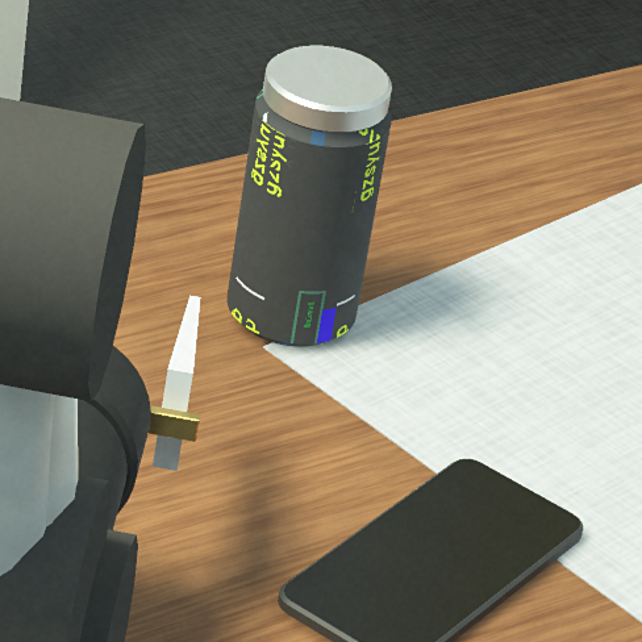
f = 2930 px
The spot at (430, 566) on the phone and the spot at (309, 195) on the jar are 0.7 feet apart.
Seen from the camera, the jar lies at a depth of 4.7 feet.
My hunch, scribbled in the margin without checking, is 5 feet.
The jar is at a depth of 4.7 feet.
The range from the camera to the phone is 4.4 feet.
